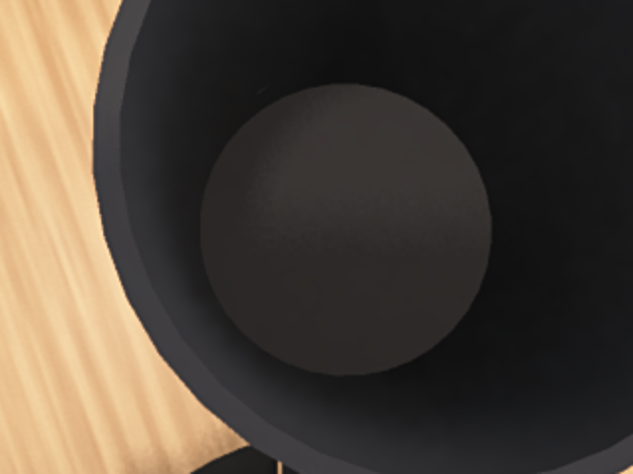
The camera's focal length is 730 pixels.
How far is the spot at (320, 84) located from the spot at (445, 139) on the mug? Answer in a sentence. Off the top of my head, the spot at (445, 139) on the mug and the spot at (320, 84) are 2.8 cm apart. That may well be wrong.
The spot at (445, 139) on the mug and the spot at (320, 84) are 3.6 cm apart.
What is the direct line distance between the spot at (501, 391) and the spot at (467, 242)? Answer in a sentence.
The direct distance between the spot at (501, 391) and the spot at (467, 242) works out to 7.3 cm.
